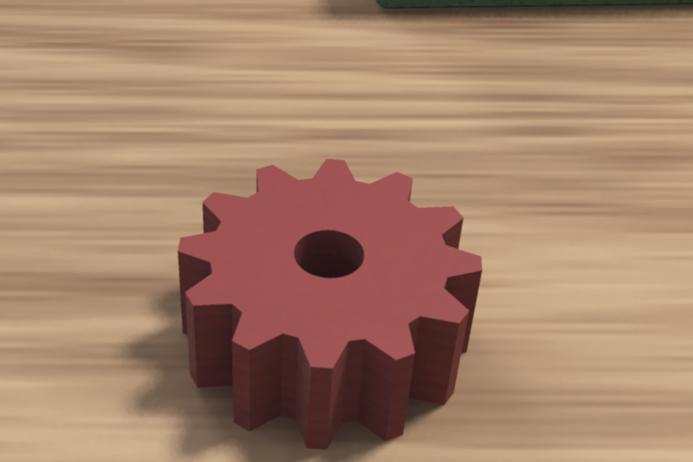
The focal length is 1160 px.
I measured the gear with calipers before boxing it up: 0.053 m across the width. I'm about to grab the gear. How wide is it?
0.053 m
